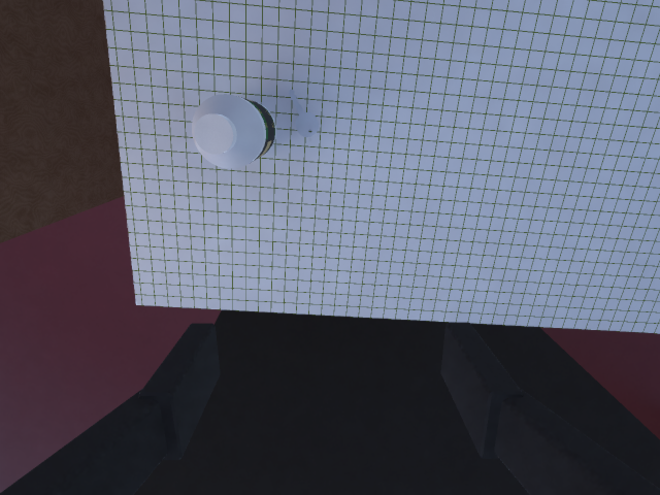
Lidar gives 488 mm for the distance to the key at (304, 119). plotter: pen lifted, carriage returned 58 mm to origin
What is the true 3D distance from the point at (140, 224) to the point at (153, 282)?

Approximately 93 mm.

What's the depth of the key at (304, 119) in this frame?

488 mm.

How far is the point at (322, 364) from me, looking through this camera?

Approximately 975 mm.

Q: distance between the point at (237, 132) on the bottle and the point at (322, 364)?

Approximately 759 mm.

